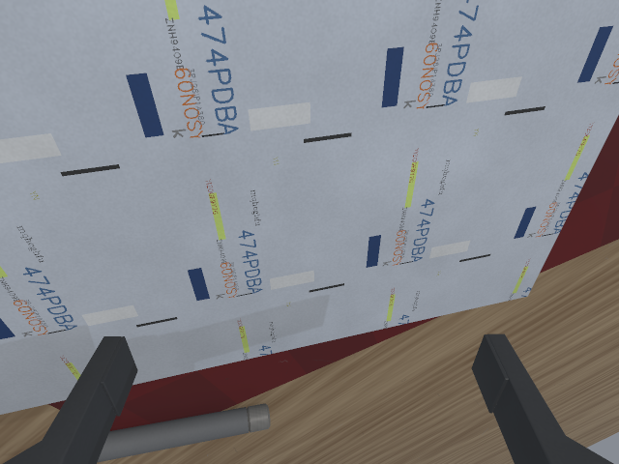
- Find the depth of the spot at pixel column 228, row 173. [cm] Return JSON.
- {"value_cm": 10.6}
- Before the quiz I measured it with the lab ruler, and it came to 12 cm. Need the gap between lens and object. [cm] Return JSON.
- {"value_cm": 12}
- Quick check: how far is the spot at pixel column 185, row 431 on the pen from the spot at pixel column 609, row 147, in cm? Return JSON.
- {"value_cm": 22}
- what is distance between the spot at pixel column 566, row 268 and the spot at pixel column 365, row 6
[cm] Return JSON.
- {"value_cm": 16.8}
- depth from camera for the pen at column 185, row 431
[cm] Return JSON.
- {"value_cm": 19.3}
